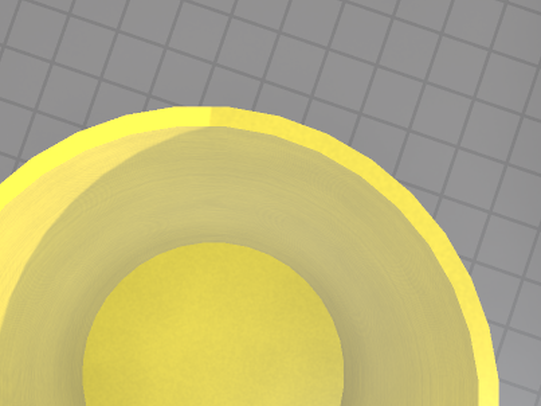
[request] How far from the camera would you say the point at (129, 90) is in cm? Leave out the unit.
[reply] 36.1
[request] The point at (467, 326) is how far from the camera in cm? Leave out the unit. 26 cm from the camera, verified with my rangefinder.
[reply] 26
